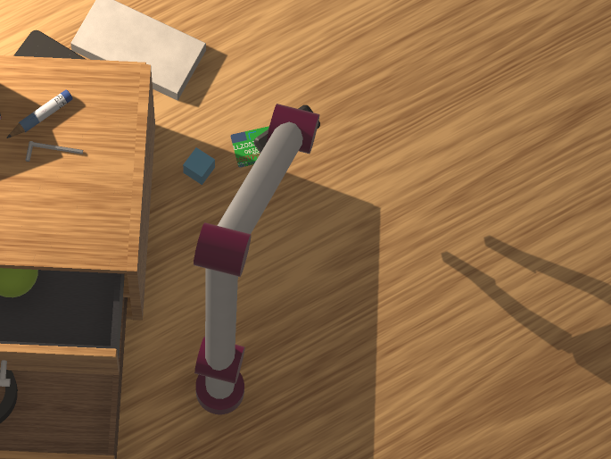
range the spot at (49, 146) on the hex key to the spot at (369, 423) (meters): 0.6
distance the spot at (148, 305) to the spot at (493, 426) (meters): 0.53
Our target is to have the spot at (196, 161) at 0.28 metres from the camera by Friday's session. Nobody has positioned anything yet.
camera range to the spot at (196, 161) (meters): 3.33
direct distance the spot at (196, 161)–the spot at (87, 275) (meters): 0.27
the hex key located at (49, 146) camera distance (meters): 3.12
